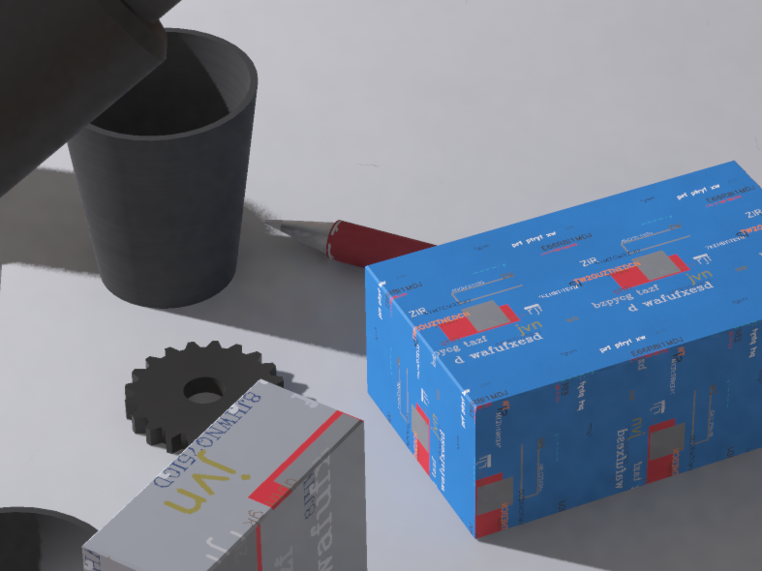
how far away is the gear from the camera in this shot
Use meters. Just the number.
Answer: 1.271
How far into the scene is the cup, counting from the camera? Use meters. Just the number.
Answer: 1.273
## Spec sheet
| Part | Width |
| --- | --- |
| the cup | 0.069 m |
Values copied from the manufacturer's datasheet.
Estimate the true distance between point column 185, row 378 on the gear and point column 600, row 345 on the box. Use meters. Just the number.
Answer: 0.171
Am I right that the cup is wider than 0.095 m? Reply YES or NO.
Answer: NO
